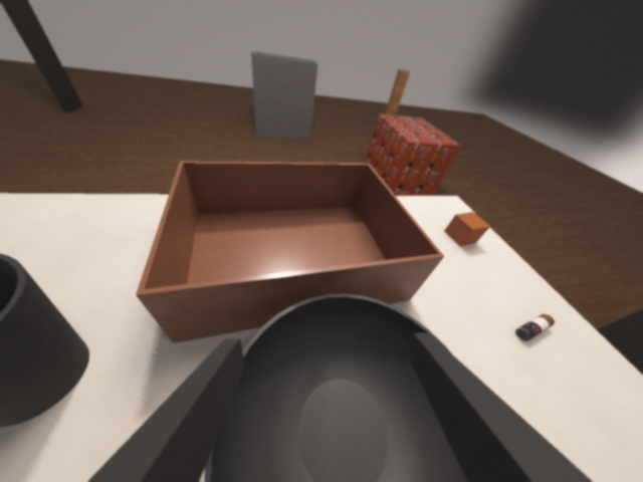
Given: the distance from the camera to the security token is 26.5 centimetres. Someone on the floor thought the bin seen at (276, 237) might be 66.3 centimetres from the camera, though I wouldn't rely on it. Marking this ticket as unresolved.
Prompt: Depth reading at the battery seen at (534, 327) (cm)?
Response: Somewhere near 25 centimetres.

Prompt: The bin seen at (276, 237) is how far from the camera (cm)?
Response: About 30.8 centimetres.

